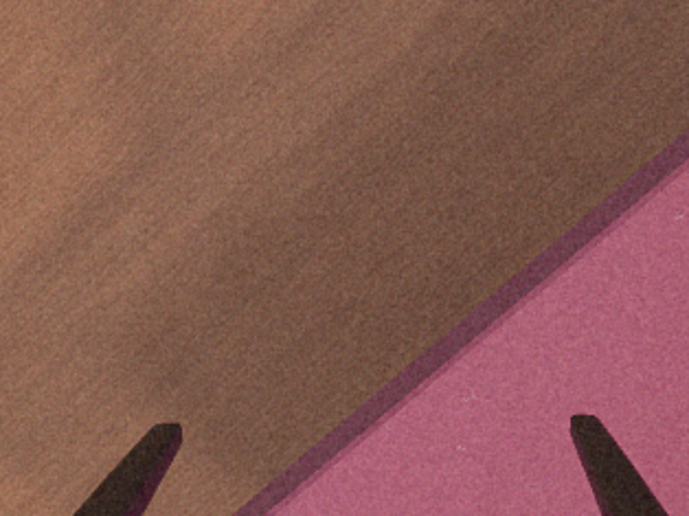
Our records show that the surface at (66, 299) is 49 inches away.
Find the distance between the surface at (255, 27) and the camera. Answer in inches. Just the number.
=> 42.5
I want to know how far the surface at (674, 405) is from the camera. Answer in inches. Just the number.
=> 12.5
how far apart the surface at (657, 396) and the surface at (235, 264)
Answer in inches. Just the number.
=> 37
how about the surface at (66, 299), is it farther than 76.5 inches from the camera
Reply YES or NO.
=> NO
